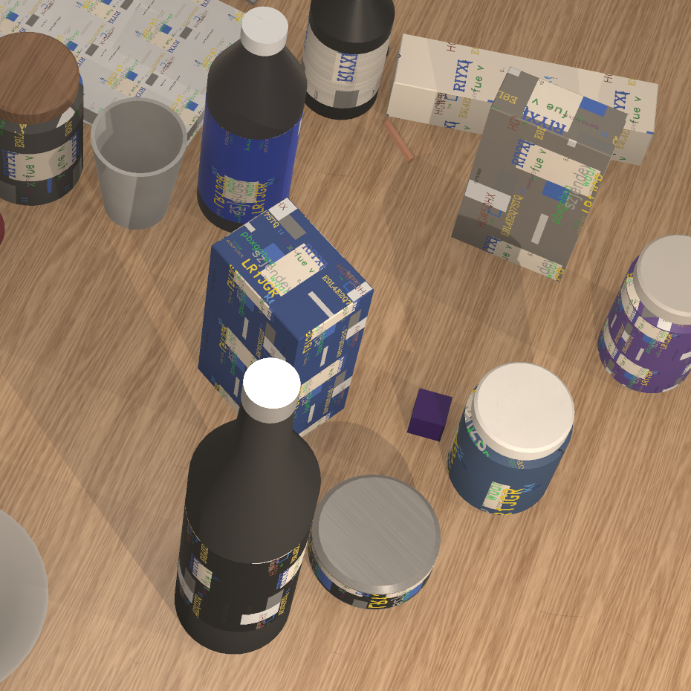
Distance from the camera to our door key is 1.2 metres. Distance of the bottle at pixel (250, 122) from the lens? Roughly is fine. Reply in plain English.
I'd estimate 1.3 metres.
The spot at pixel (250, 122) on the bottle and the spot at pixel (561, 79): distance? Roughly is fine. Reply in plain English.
Looks like 0.3 metres.
